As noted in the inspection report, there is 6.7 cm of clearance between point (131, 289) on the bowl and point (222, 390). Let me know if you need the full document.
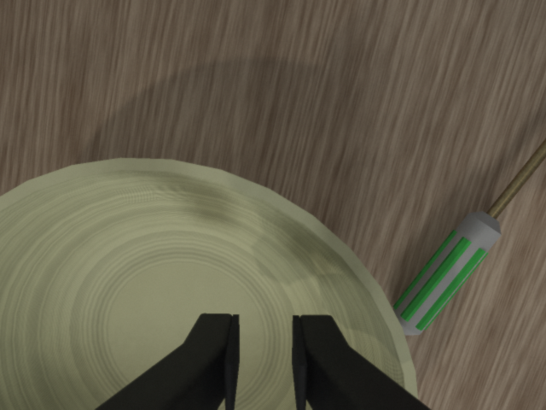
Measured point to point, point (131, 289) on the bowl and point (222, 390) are 6.7 cm apart.
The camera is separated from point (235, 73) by 16.1 cm.
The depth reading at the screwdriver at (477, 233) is 15.9 cm.
